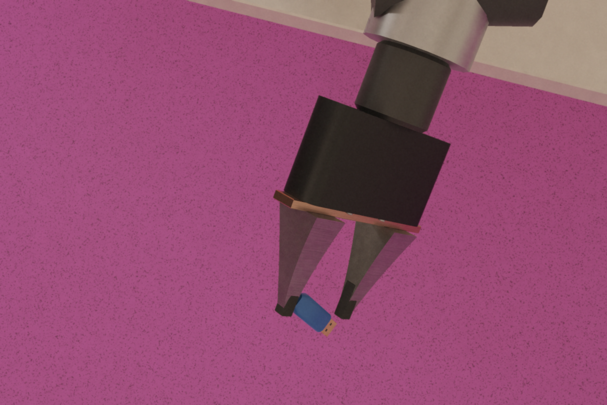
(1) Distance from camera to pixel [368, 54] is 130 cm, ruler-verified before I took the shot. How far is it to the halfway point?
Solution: 65 cm
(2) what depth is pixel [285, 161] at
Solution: around 125.6 cm
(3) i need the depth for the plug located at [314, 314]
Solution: around 39.6 cm
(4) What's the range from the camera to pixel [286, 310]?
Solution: around 38 cm
